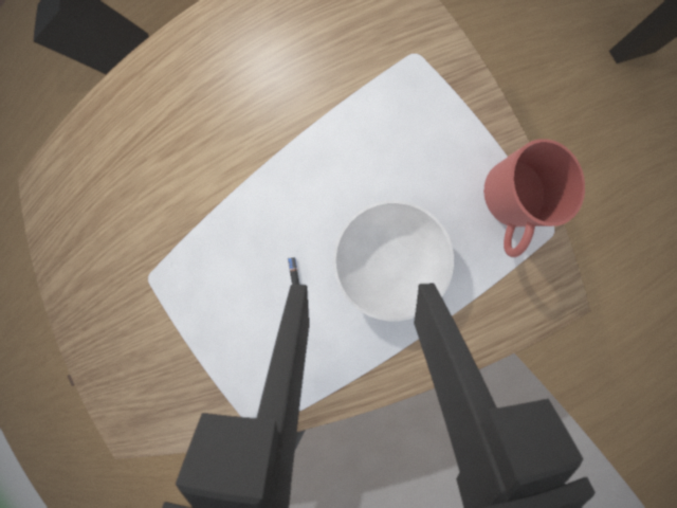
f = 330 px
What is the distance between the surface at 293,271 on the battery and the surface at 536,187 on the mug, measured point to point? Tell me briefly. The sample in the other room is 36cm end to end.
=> Estimated: 31.6cm.
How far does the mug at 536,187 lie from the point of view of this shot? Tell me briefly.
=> Roughly 34.8cm.
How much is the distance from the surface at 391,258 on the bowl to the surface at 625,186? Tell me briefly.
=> That's roughly 120.9cm.
